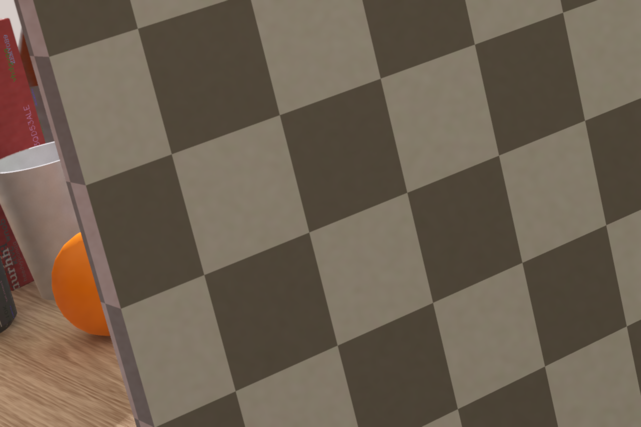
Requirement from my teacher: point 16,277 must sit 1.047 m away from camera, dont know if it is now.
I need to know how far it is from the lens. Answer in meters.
Around 1.315 m.
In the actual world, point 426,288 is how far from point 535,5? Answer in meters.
Around 0.141 m.
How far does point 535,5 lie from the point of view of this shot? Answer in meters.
Around 0.776 m.
